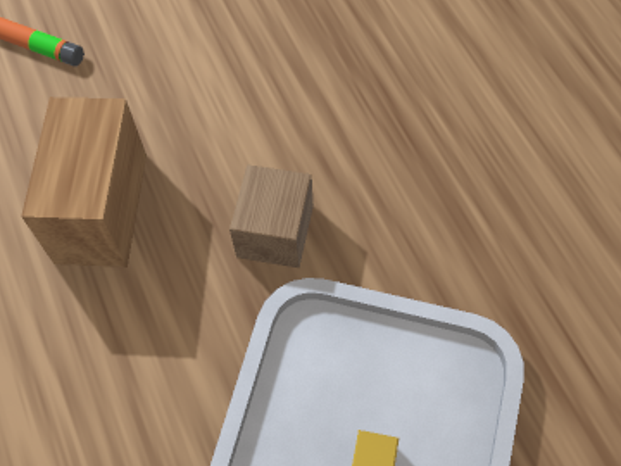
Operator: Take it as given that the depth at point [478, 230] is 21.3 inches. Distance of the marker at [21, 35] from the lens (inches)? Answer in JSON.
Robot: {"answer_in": 23.9}
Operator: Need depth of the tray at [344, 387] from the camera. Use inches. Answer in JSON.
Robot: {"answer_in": 19.5}
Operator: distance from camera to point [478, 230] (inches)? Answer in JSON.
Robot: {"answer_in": 21.3}
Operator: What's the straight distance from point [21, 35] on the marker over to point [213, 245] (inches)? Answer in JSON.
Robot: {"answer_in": 8.4}
